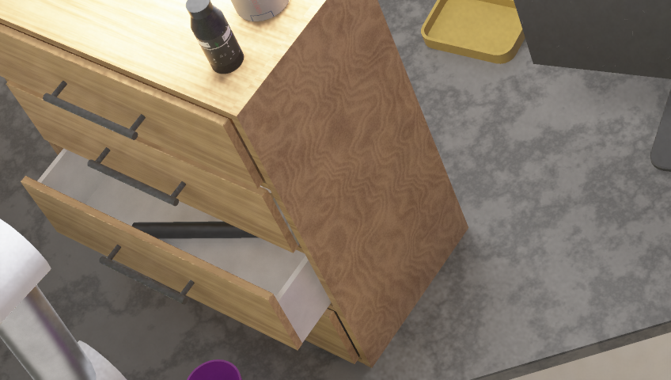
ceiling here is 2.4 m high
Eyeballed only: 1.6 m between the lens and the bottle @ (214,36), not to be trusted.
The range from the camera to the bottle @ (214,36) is 2.1 m.
